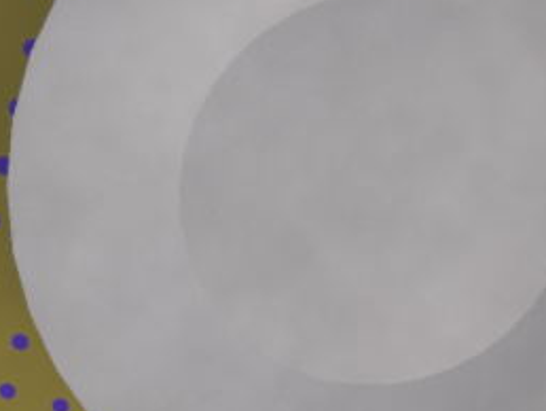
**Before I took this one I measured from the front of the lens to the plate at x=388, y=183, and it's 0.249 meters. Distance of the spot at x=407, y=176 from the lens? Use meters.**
0.249

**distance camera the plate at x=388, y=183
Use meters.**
0.249

